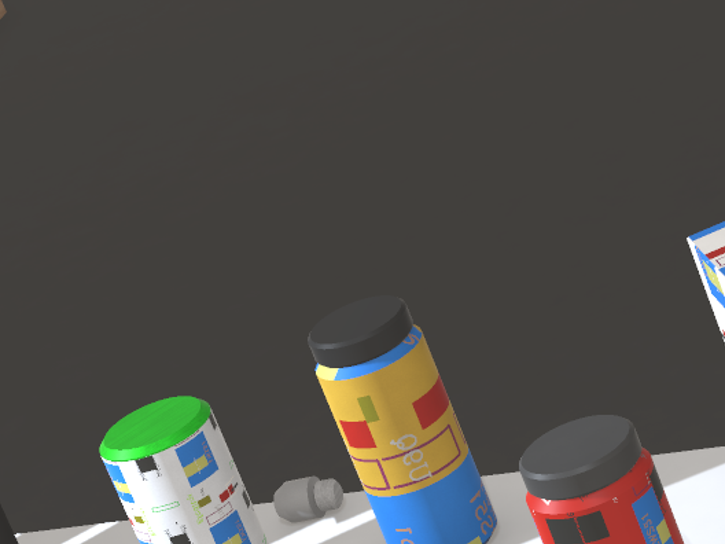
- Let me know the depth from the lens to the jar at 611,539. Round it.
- 1.7 meters.
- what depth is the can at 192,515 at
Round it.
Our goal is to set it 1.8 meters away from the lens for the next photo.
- 1.9 meters.
